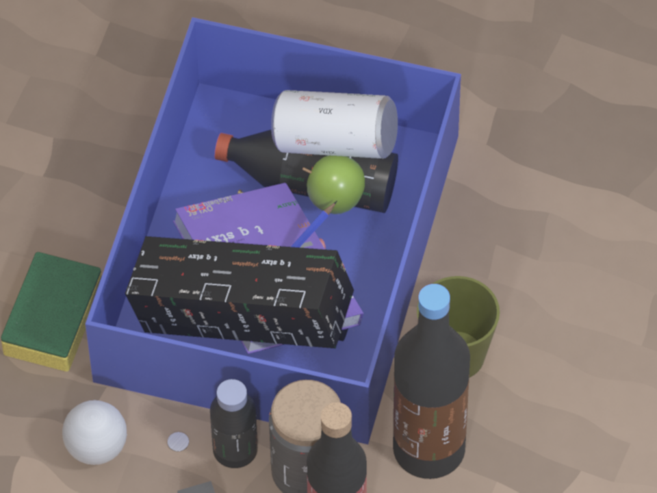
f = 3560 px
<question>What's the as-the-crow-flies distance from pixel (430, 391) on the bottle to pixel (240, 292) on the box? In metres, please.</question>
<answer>0.23</answer>
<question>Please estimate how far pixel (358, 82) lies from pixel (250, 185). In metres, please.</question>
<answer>0.16</answer>
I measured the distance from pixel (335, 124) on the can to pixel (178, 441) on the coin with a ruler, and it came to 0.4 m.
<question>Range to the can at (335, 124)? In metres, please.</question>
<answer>4.03</answer>
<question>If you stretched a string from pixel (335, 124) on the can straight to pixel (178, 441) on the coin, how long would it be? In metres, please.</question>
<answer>0.4</answer>
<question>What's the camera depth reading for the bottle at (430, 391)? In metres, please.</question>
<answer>3.81</answer>
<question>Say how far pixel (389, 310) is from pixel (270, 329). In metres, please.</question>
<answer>0.14</answer>
